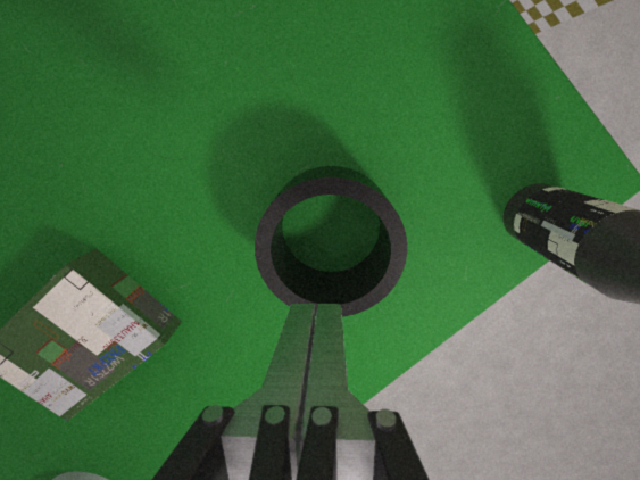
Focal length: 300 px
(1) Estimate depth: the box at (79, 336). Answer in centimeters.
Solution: 24.2
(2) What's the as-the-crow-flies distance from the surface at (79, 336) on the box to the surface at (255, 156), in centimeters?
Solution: 19.7
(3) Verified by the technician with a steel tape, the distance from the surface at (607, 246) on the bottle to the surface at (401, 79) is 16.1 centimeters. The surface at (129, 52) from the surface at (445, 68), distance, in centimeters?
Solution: 22.4
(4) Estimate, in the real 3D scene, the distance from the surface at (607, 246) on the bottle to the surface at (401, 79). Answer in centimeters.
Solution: 16.1
